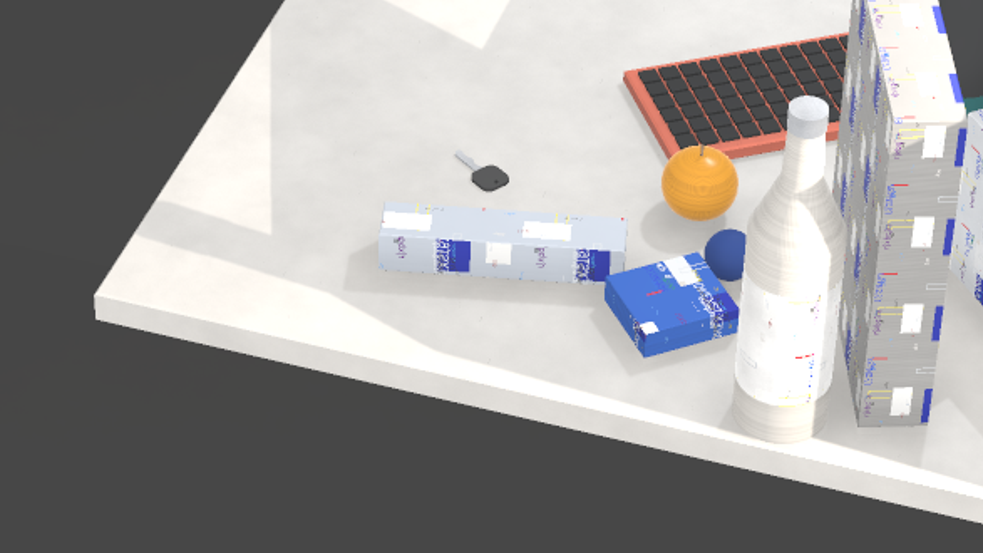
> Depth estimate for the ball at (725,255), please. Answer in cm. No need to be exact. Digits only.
284
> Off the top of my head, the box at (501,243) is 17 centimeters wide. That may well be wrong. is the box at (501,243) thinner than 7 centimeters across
Yes.
